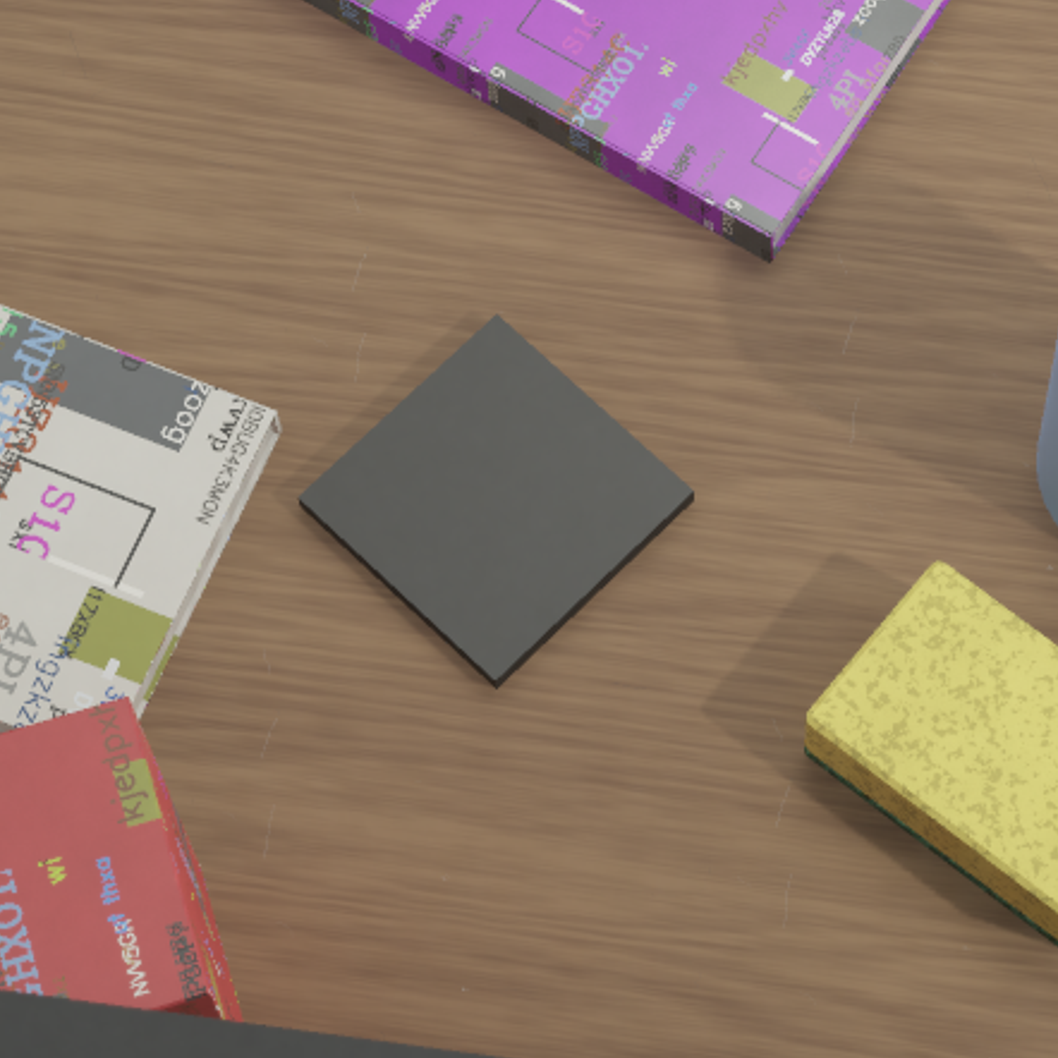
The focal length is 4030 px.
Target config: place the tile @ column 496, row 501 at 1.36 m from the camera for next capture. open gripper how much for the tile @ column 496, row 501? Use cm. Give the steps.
Distance from the camera ≈ 131.6 cm
Edge pixels: (398, 597), (592, 402)
Apparent span = √((592 − 398)² + (597 − 402)²) = 275 px
Real span = distance from the camera × apparent span ÷ focal length = 131.6 × 275 ÷ 4030 = 9.0 cm
